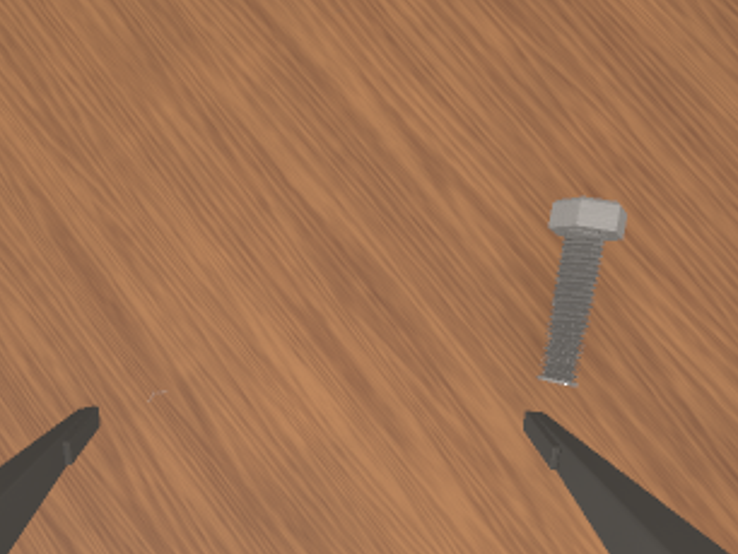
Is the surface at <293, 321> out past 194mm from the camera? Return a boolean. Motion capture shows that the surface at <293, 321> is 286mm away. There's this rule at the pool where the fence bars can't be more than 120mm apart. True.
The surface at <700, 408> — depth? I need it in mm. Approx. 276mm.
